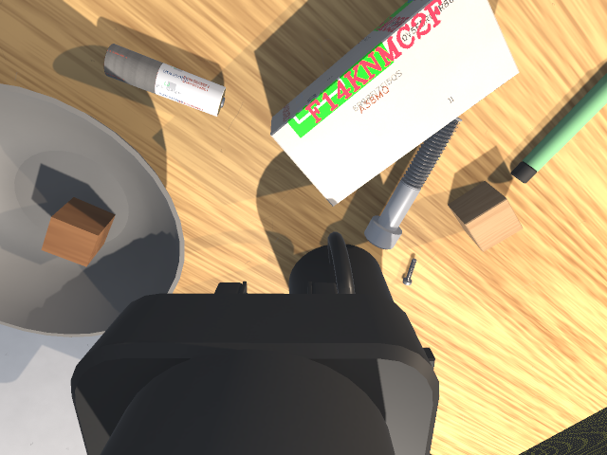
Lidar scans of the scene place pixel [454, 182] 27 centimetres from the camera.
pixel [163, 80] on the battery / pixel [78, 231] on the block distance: 11 centimetres
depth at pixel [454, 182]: 27 centimetres
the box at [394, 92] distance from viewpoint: 19 centimetres
